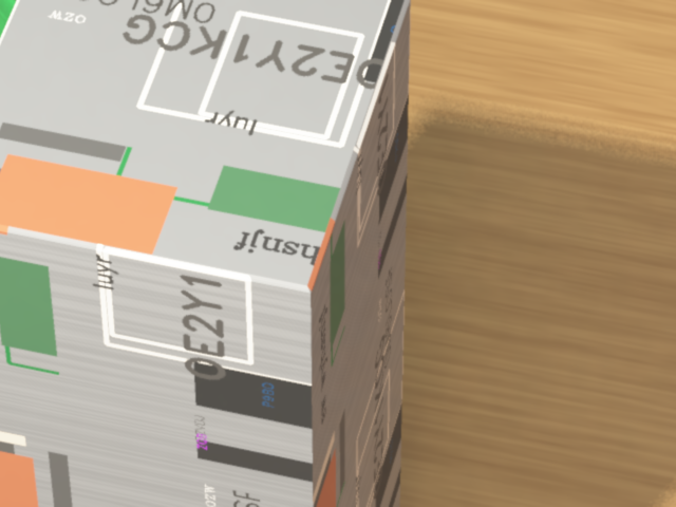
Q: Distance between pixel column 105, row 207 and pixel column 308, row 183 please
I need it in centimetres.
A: 3.5 centimetres.
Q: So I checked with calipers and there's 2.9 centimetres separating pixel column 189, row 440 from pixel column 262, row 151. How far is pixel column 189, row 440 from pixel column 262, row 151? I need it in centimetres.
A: 2.9 centimetres.
